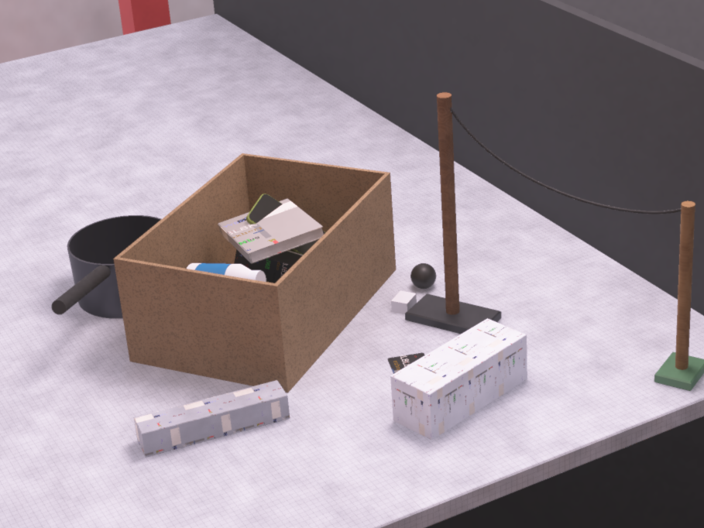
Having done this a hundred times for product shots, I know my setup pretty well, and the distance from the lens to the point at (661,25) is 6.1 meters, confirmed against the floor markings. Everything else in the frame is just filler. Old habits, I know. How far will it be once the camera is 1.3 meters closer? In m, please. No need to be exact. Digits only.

4.8

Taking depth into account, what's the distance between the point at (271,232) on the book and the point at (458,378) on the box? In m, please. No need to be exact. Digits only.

0.4

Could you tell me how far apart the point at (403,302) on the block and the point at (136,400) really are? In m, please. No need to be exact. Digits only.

0.4

